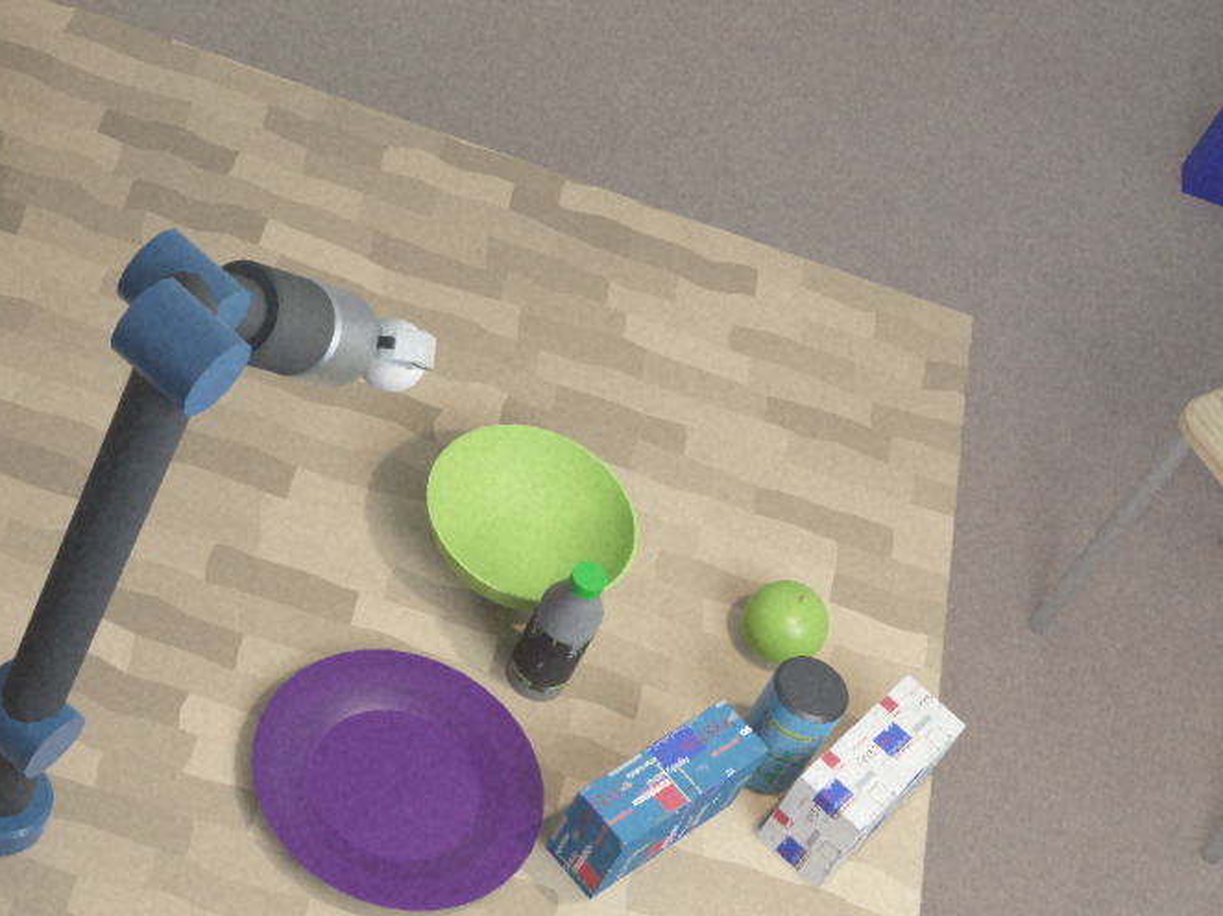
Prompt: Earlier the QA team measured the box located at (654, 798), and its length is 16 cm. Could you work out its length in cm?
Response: 16 cm

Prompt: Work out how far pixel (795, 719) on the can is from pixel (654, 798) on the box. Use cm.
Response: Approximately 12 cm

